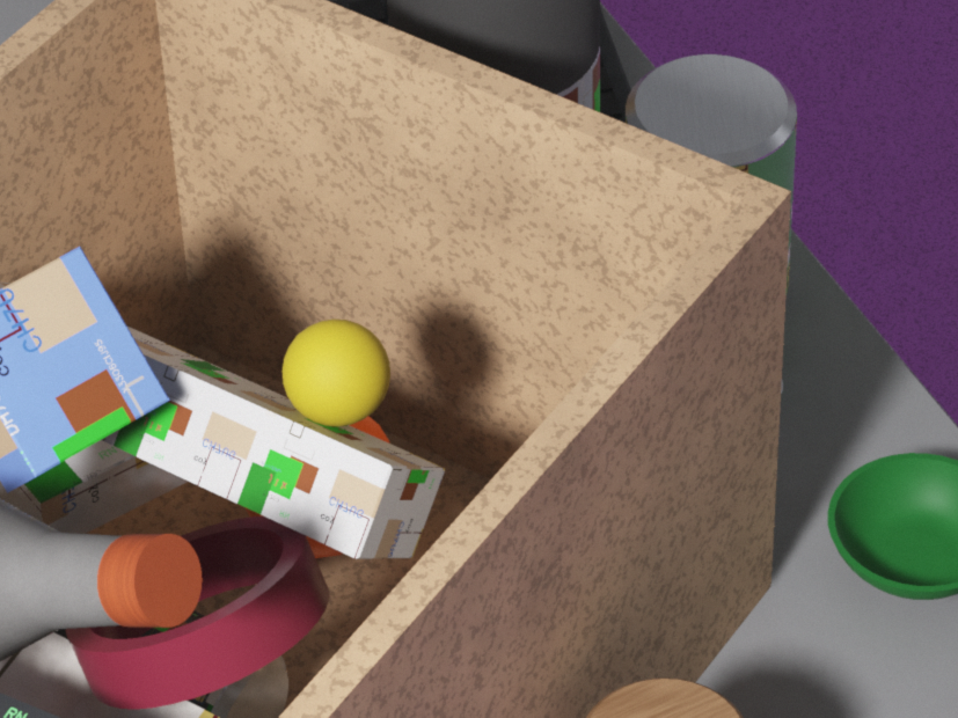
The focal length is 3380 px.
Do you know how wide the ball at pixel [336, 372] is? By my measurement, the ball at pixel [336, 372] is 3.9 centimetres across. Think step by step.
Physical size ≈ 3.9 cm (as stated)
So the width is 3.9 cm.
